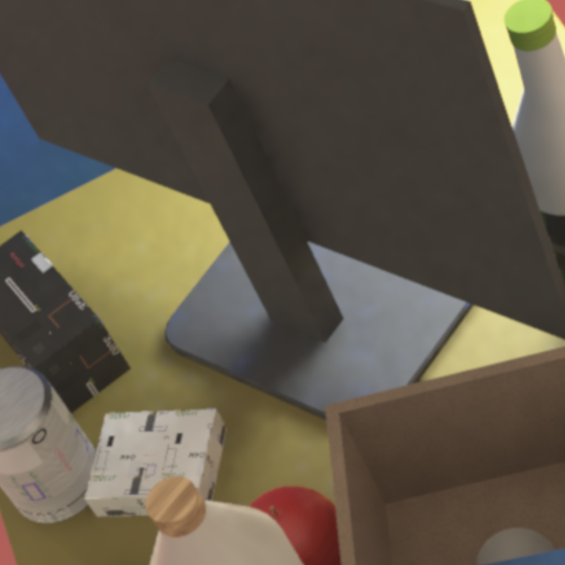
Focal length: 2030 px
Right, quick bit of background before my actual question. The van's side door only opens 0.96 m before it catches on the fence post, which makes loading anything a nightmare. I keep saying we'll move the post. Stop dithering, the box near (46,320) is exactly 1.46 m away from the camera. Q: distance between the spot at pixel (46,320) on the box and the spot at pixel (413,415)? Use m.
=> 0.32
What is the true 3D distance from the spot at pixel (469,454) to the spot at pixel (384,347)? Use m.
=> 0.14
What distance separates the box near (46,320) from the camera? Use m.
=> 1.46
